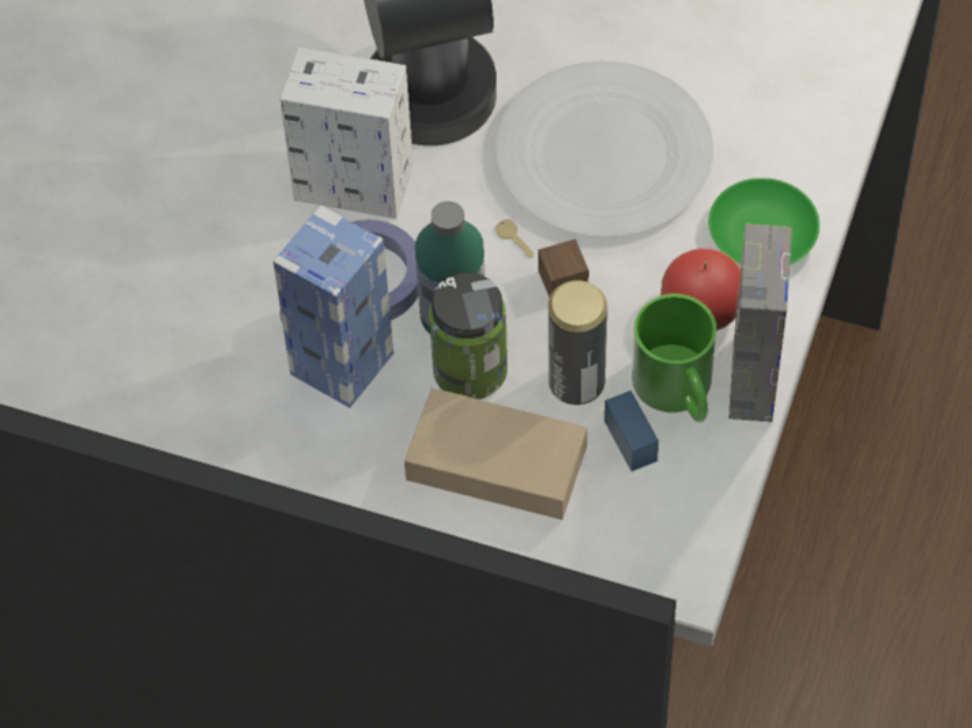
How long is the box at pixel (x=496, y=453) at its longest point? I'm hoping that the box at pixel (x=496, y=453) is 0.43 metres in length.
0.15 metres
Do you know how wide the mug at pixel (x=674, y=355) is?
0.07 metres
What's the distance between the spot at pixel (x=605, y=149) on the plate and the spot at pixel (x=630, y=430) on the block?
0.34 metres
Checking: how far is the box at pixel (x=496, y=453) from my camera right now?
2.4 metres
